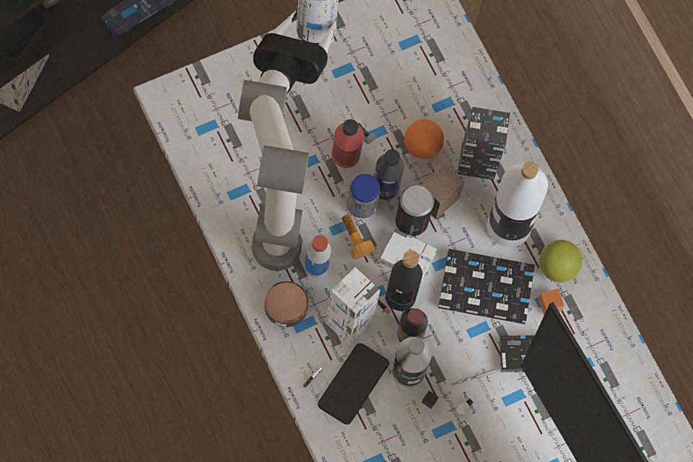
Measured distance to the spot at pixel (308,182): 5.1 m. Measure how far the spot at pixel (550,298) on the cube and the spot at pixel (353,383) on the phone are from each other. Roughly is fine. 0.5 m
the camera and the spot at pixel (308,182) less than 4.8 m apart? no
